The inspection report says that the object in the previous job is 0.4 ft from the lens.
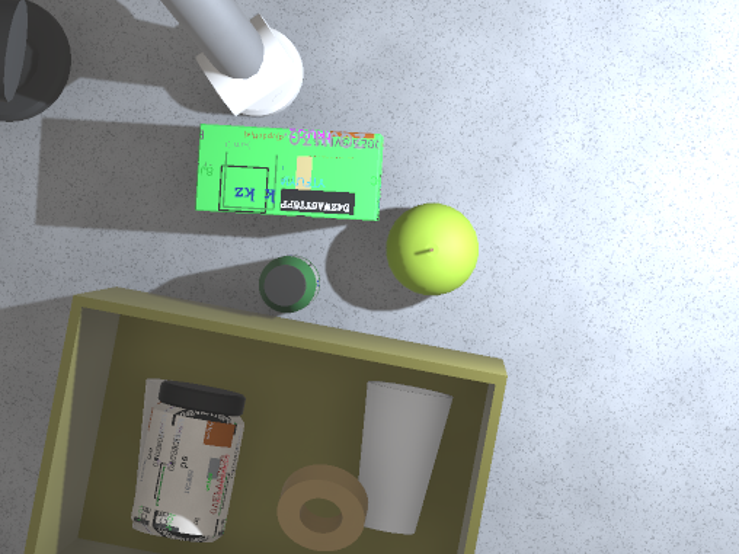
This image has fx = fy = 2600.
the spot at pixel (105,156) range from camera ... 6.5 ft.
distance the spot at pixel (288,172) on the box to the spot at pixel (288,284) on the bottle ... 0.3 ft.
